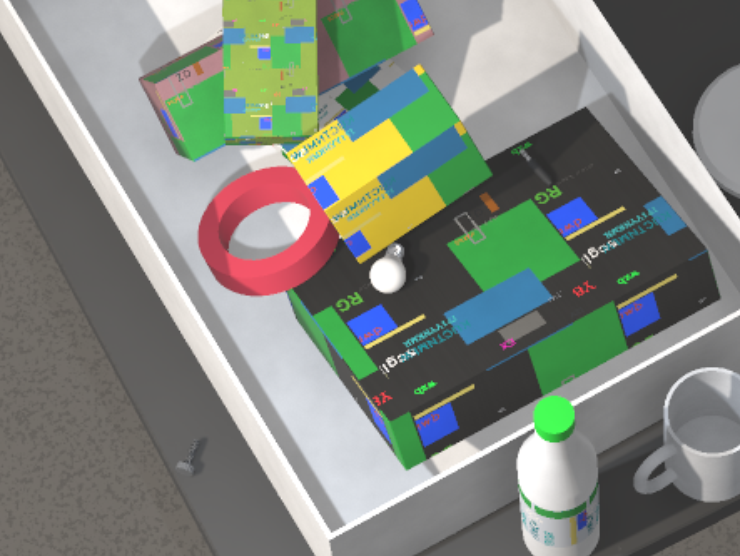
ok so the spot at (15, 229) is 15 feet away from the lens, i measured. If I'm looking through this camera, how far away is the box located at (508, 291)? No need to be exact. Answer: 11 feet
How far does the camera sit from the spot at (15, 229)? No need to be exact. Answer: 15 feet
